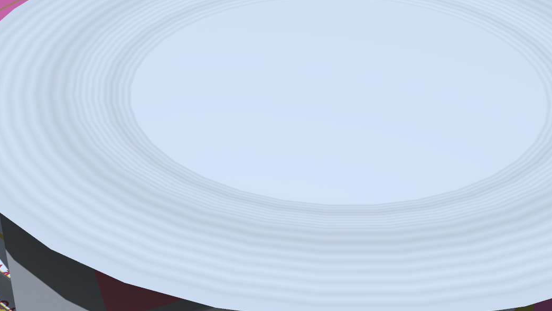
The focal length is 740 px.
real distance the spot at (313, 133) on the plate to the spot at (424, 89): 1.6 inches
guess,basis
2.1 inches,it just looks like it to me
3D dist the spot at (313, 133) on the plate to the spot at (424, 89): 1.6 inches
